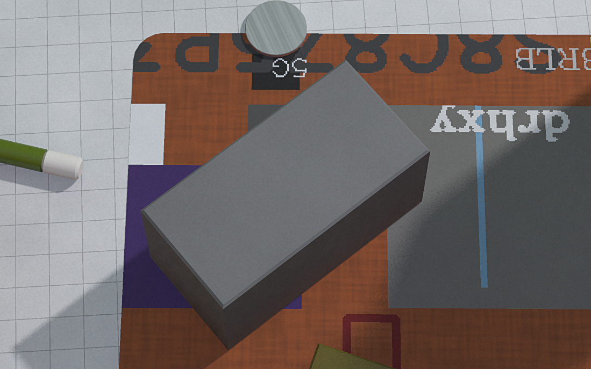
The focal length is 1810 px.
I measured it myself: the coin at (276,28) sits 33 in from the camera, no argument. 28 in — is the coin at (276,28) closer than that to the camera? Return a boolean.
false

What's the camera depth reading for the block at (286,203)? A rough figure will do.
29 in

